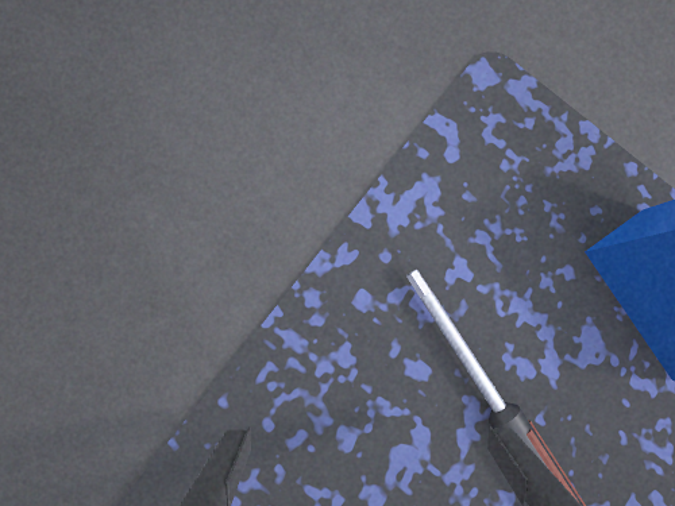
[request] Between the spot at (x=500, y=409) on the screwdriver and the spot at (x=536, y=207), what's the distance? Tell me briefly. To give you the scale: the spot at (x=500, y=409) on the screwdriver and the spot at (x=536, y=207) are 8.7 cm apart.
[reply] 8.7 cm, as you mentioned.
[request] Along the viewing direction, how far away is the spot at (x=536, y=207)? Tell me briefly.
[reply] 16.1 cm.
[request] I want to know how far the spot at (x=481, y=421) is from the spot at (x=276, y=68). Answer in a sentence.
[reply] It comes to 16.6 cm.
